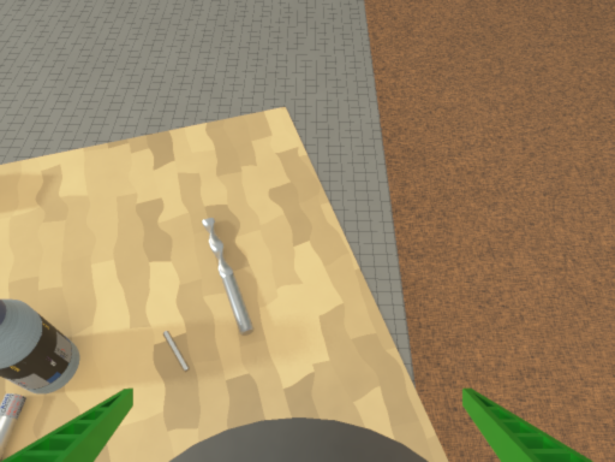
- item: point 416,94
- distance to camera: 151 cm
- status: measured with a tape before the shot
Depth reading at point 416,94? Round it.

151 cm

